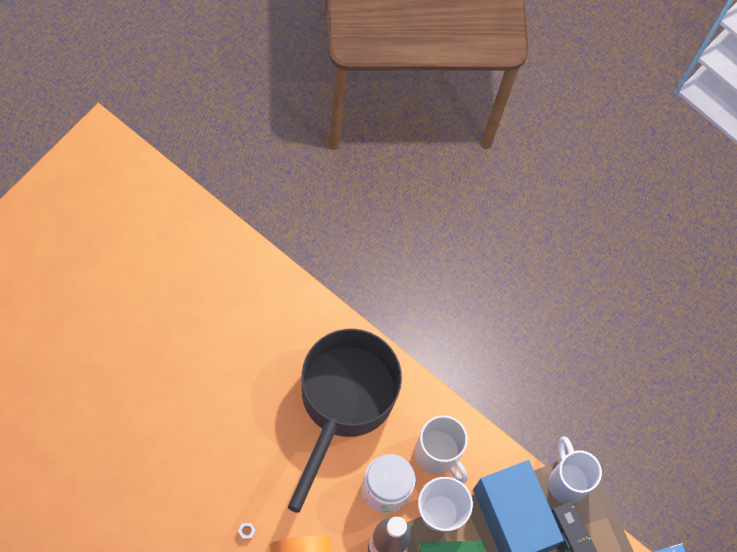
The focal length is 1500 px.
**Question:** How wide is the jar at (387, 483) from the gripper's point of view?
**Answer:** 0.3 feet.

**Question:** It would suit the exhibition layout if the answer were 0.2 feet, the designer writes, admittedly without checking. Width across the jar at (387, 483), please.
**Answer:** 0.3 feet.

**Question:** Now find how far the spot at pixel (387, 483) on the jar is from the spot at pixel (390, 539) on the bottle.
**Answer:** 0.4 feet.

